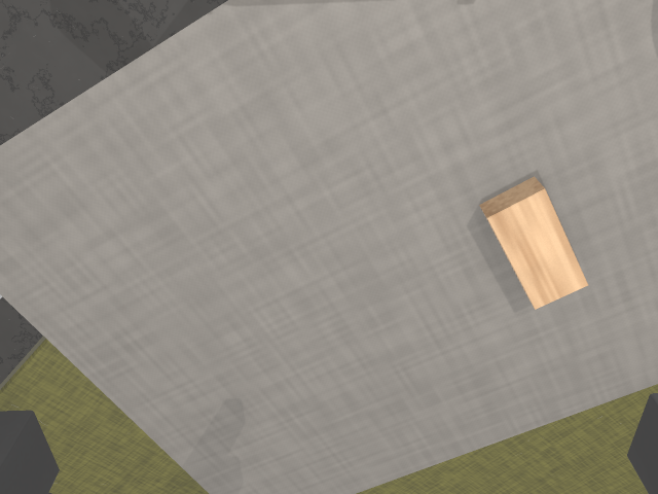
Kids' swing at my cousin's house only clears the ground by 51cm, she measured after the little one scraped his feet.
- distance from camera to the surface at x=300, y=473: 42cm
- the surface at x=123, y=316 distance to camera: 35cm
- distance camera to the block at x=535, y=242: 30cm
